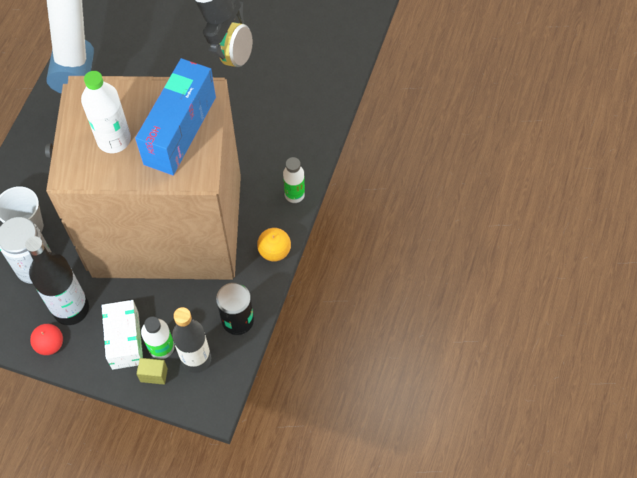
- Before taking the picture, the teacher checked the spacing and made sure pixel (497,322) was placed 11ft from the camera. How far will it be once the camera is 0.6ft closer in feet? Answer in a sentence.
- That would be 10.4ft.
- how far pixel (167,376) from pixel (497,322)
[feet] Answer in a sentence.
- It comes to 4.3ft.
